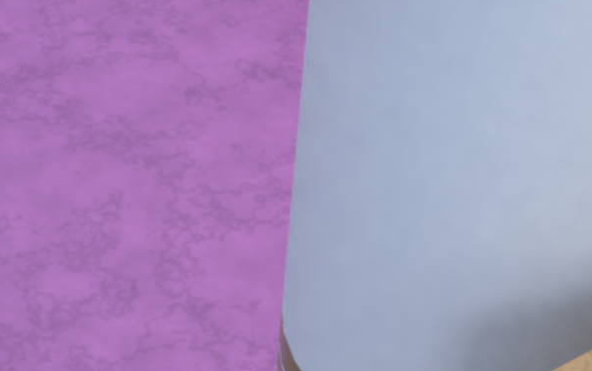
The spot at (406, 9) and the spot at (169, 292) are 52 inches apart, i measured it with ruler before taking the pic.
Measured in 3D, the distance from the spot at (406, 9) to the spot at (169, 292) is 52 inches.
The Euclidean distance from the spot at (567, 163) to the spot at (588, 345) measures 1.7 inches.
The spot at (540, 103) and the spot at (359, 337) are 2.6 inches apart.
